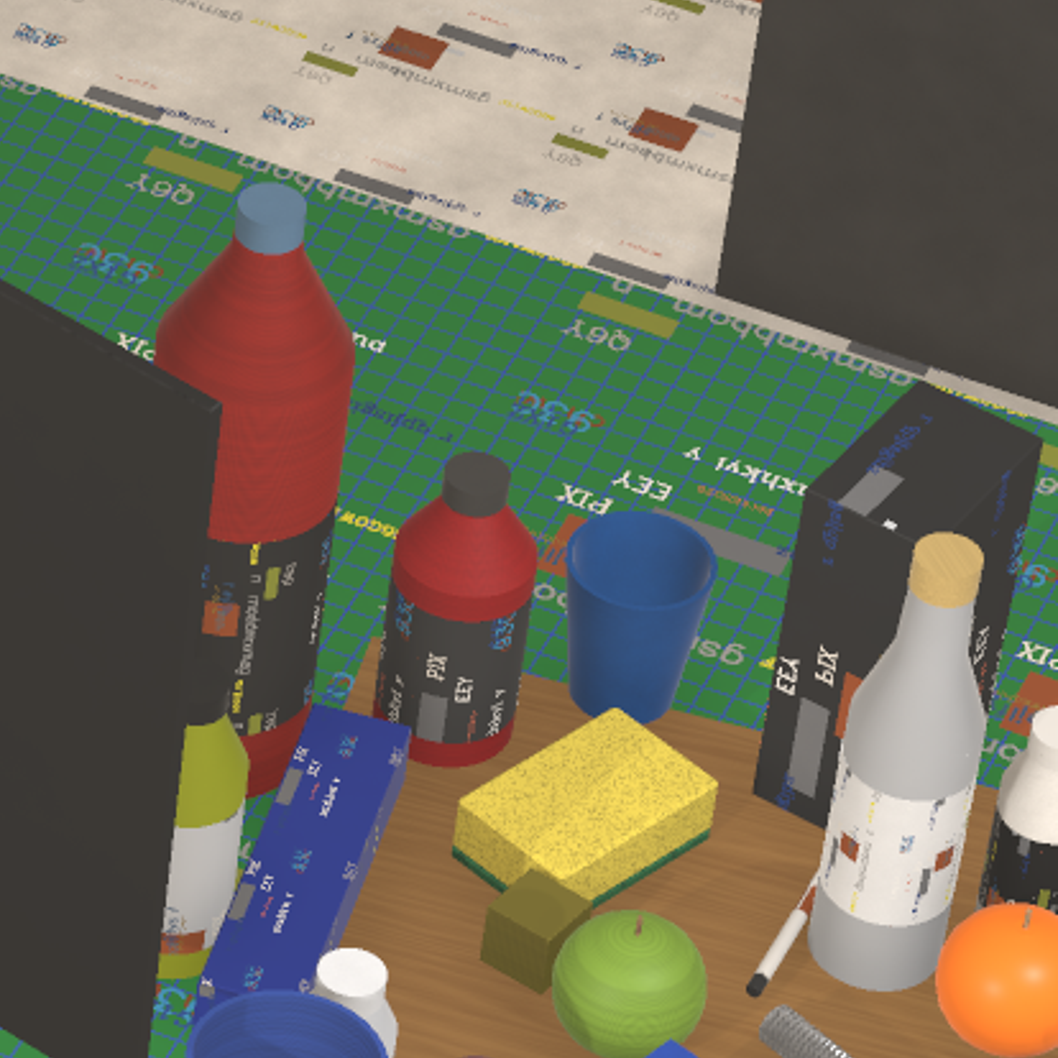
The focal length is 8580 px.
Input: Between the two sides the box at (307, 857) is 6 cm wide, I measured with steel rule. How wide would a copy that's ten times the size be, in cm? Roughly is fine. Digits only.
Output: 60
